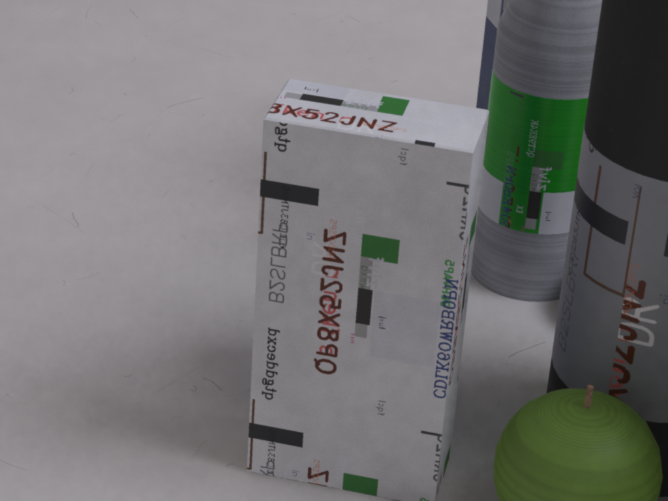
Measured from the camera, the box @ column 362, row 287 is 77.1 cm away.
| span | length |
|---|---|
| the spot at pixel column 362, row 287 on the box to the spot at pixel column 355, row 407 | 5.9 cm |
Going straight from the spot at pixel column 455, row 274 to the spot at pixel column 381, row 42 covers 50.4 cm.
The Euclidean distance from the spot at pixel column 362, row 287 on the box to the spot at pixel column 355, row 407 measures 5.9 cm.
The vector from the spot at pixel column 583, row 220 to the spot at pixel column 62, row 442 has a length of 24.9 cm.
